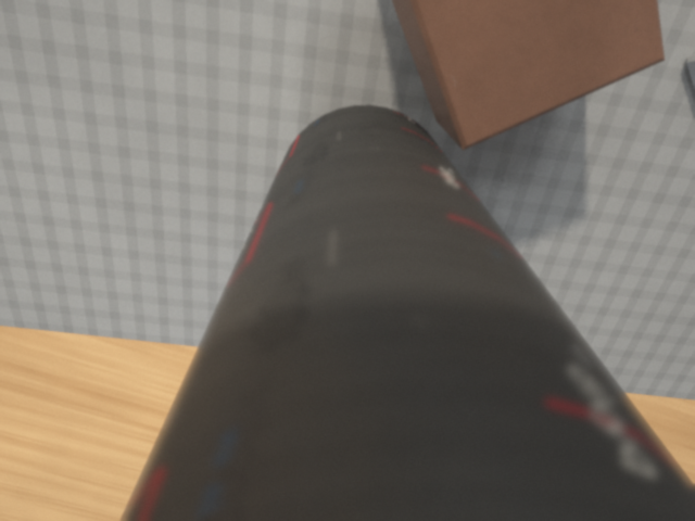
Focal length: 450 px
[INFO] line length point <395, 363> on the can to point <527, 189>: 129 mm
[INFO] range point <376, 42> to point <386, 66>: 7 mm
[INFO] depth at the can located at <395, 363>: 31 mm
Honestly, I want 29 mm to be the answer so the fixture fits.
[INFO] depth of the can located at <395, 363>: 31 mm
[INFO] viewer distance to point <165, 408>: 190 mm
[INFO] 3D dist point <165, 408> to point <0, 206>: 98 mm
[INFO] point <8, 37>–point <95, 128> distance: 30 mm
